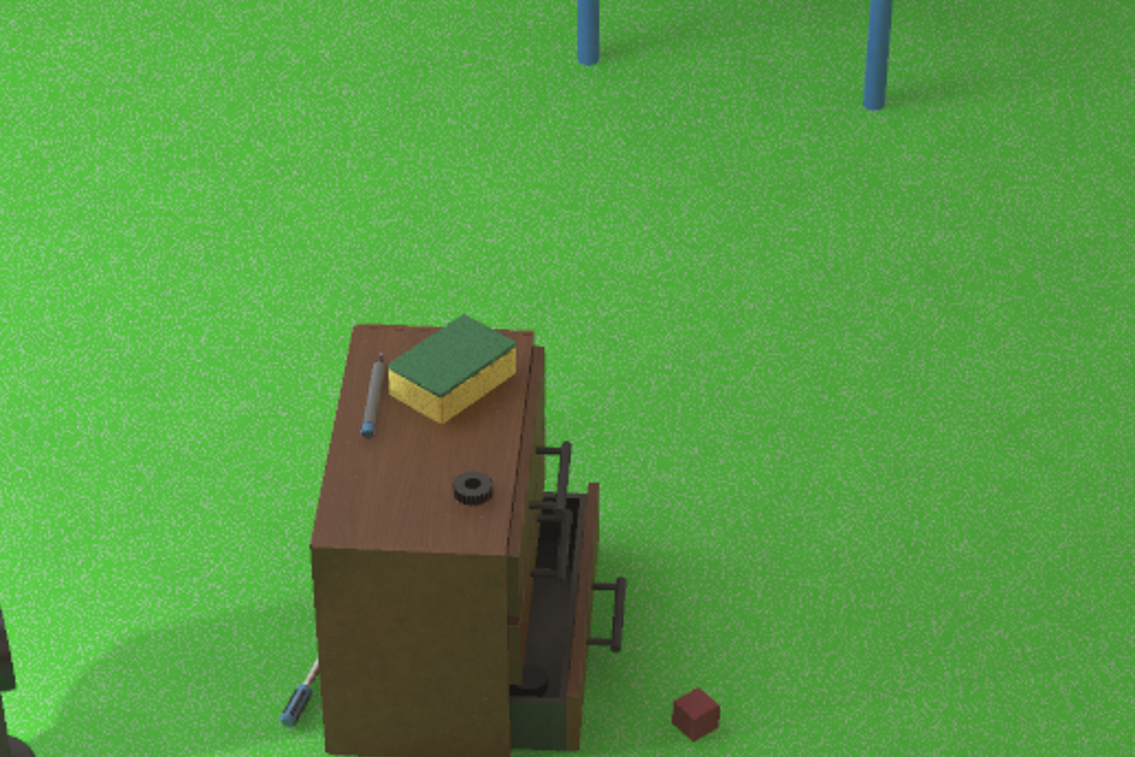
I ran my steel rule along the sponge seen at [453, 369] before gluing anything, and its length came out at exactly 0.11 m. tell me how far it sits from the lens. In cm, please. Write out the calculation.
Real span ≈ 11.0 cm (given)
Edge pixels: (404, 402), (501, 334)
Apparent span = √((501 - 404)² + (402 - 334)²) = 118 px
Focal length ≈ 3140 px
Distance from the camera = focal length · real span / apparent span = 3140 · 11.0 / 118 = 292.7 cm
